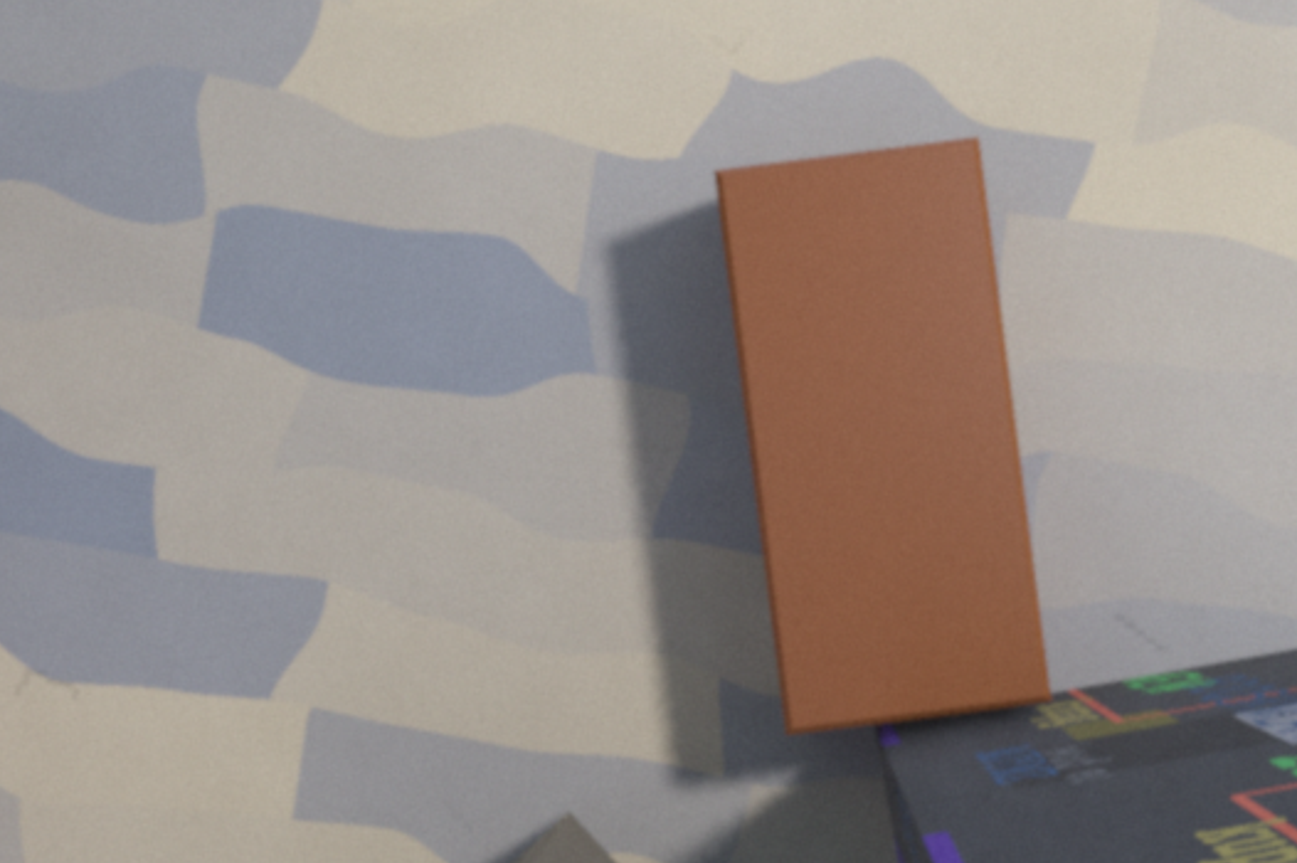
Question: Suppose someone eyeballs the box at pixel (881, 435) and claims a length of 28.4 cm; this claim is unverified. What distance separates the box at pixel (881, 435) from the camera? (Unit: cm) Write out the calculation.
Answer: Real size ≈ 6.6 cm
Edge pixels: (846, 153), (918, 716)
Apparent size = sqrt((918 - 846)^2 + (716 - 153)^2) = 568 px
Focal length ≈ 2280 px
Distance from the camera = focal length * real size / apparent size = 2280 * 6.6 / 568 = 26.5 cm
